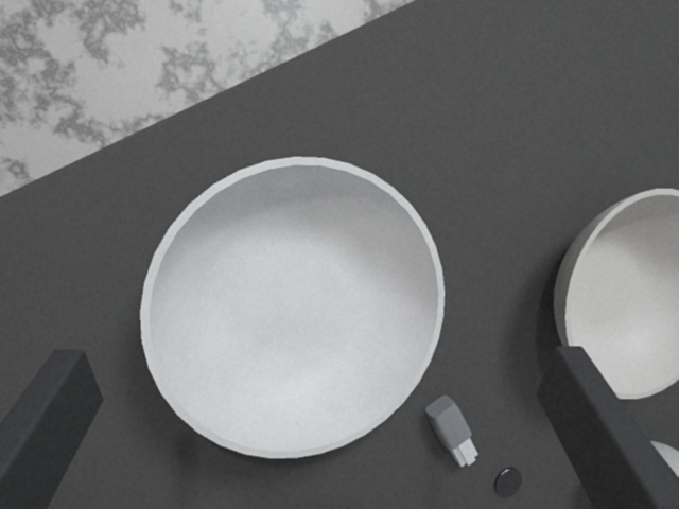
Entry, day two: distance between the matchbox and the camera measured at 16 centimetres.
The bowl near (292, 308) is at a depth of 21 centimetres.
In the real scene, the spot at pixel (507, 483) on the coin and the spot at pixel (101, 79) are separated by 89 centimetres, point to point.
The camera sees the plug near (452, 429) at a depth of 24 centimetres.
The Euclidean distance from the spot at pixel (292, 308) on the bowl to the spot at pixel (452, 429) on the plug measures 11 centimetres.
